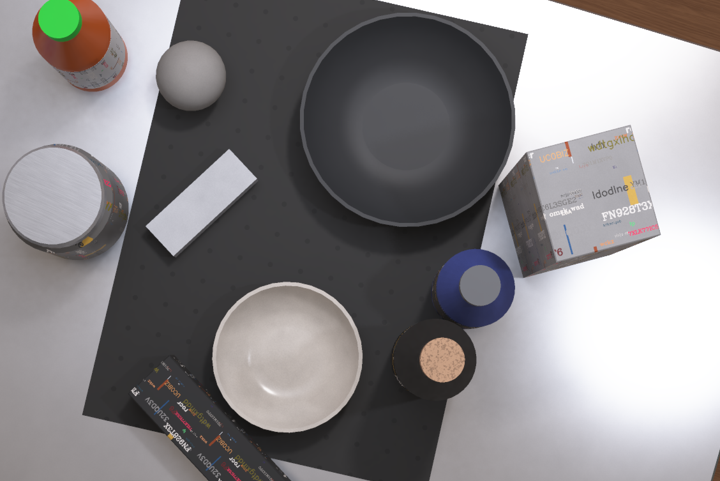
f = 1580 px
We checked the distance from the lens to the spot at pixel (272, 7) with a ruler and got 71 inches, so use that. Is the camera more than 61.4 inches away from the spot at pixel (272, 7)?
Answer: Yes.
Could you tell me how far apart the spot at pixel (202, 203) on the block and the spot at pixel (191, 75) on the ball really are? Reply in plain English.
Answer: It comes to 5.7 inches.
